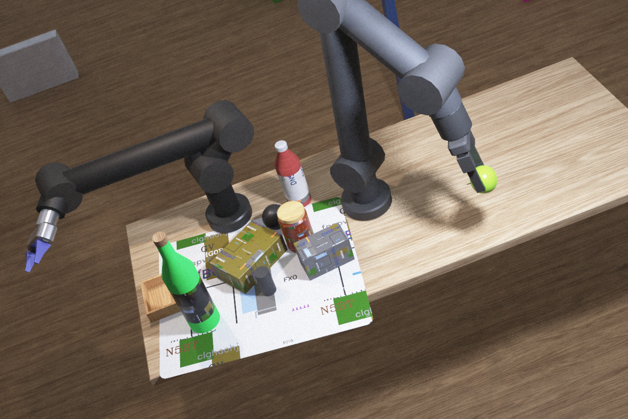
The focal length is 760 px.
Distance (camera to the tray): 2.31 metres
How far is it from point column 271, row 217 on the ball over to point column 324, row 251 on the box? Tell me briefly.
I get 0.26 metres.
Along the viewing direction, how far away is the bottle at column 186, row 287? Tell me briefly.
The depth is 2.04 metres.
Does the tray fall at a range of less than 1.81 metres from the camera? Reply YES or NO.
NO.
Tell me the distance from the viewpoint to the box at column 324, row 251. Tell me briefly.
That's 2.18 metres.
